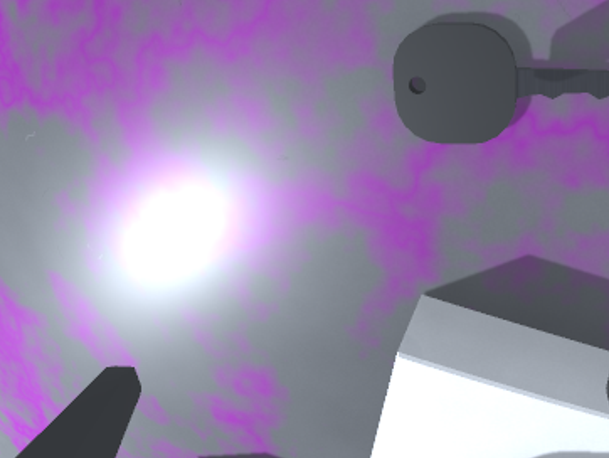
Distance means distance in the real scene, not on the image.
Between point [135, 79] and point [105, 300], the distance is 3.3 inches.
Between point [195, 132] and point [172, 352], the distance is 3.3 inches.
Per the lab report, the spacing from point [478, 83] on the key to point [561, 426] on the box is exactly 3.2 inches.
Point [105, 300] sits 8.2 inches from the camera.
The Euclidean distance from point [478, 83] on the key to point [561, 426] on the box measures 3.2 inches.
